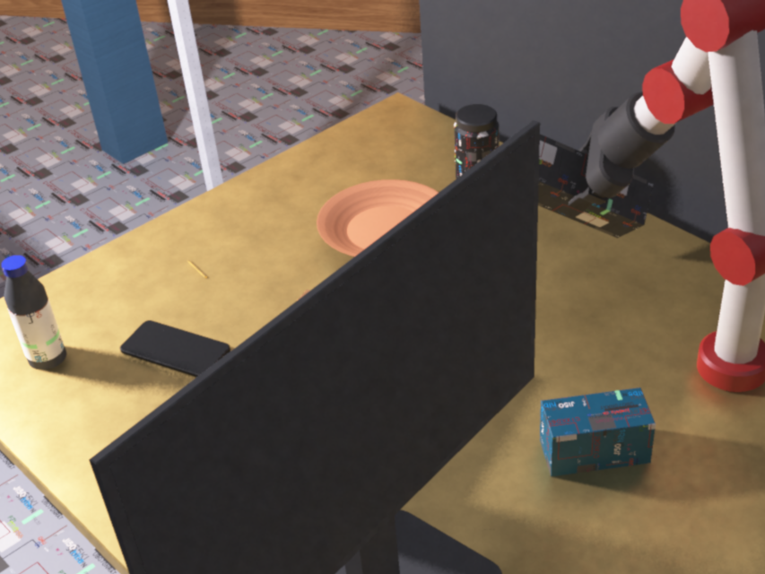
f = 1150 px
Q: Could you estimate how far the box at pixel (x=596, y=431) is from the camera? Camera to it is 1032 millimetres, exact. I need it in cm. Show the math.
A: Distance = 103.2 cm (your figure)
Answer: 103.2 cm
